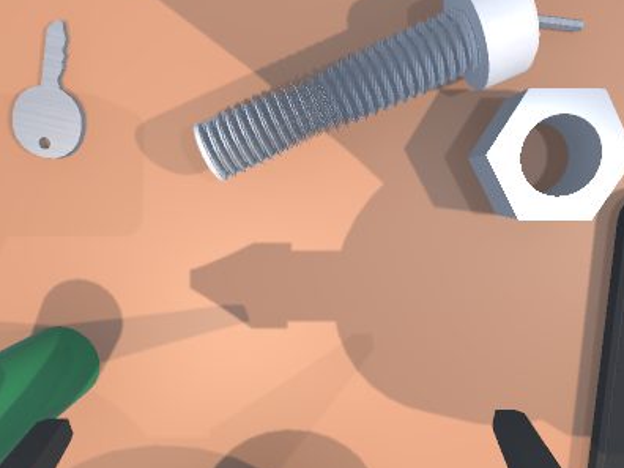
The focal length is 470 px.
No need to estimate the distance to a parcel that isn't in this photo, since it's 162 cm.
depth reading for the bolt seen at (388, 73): 14 cm.
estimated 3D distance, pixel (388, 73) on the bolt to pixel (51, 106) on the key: 11 cm.
